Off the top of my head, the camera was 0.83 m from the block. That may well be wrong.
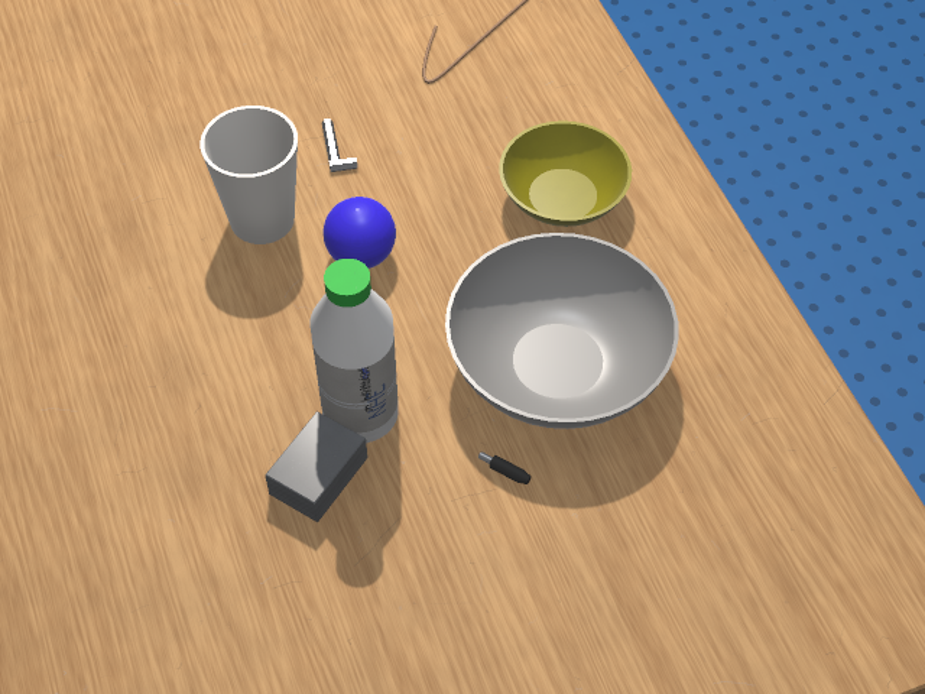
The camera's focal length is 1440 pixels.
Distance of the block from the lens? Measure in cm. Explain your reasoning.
True size ≈ 6.7 cm
Endpoints: (287, 504), (345, 428)
Size in the image = sqrt((345 - 287)^2 + (504 - 428)^2) = 96 px
Distance = focal length * true size / size in the image = 1440 * 6.7 / 96 = 100.5 cm
